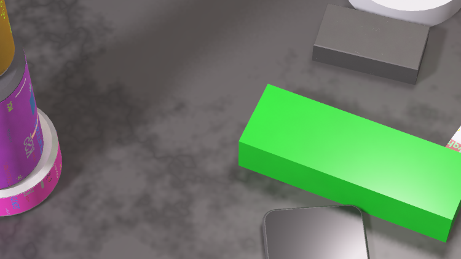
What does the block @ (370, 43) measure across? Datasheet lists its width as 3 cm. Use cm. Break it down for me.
Actual span = 3.0 cm, as given
There's nothing to calculate: the width is 3.0 cm.
